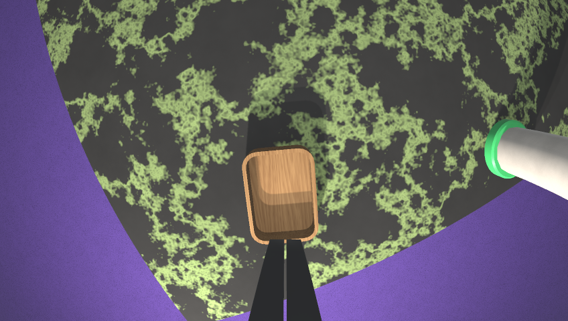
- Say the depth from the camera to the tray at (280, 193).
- Approximately 375 millimetres
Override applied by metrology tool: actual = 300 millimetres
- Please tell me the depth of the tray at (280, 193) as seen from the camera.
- 300 millimetres
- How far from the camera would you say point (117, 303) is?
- Approximately 901 millimetres
